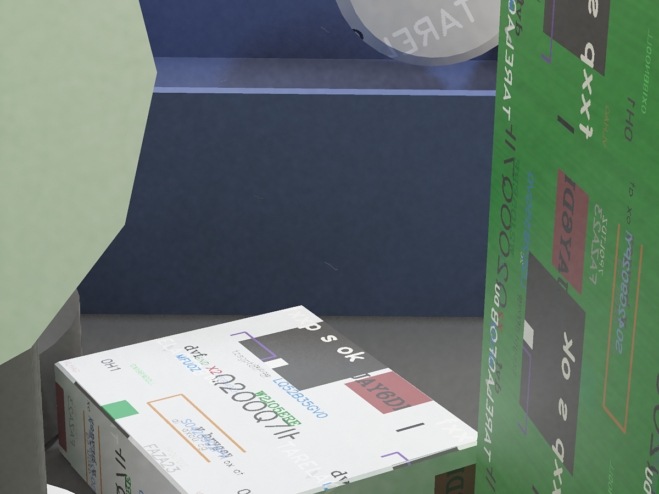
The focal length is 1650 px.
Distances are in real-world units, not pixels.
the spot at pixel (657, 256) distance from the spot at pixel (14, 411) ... 4.5 inches
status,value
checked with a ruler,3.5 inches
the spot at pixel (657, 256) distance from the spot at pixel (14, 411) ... 3.5 inches
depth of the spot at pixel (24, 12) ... 6.9 inches
